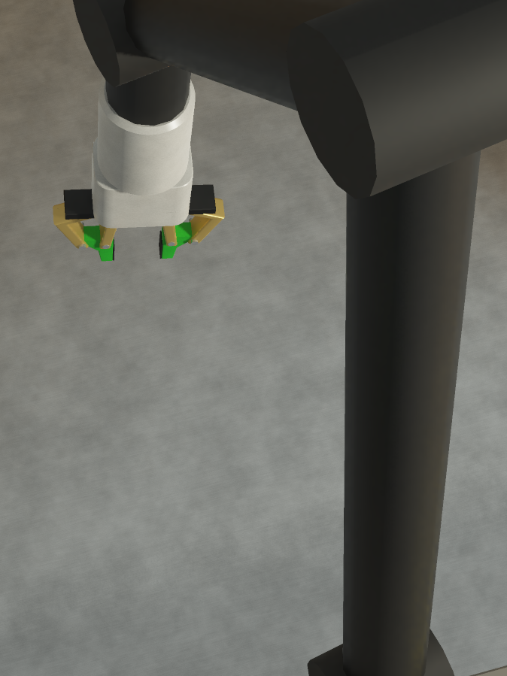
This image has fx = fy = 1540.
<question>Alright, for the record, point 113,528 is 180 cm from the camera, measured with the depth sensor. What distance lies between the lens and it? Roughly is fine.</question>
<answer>180 cm</answer>
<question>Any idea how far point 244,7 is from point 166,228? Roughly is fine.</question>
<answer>35 cm</answer>
